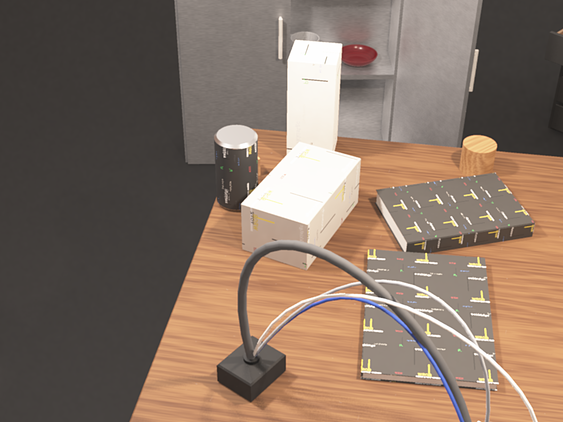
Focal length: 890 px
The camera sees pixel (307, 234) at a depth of 1.247 m.
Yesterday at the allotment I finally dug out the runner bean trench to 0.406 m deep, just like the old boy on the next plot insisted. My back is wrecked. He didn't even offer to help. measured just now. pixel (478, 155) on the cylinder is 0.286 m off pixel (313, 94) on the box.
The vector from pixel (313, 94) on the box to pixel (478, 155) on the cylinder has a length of 0.286 m.
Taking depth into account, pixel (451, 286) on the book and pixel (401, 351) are 0.151 m apart.
